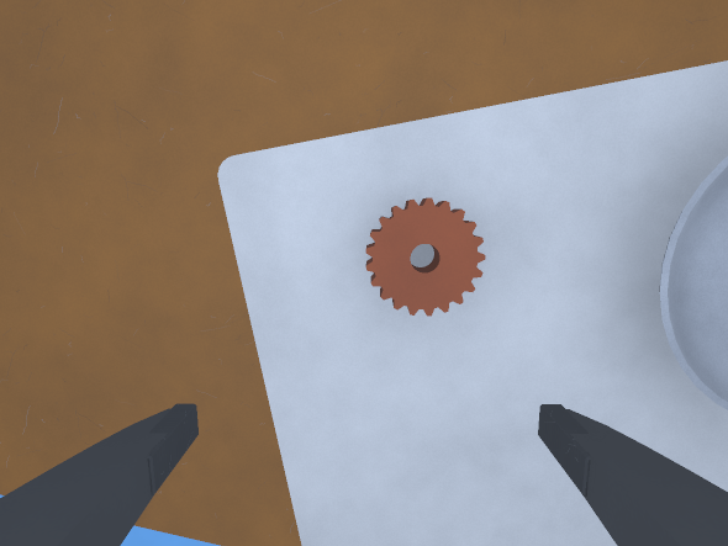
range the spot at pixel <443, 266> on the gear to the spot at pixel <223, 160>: 110 mm
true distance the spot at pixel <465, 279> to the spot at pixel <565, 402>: 86 mm
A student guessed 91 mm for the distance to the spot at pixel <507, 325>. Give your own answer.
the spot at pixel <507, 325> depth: 190 mm
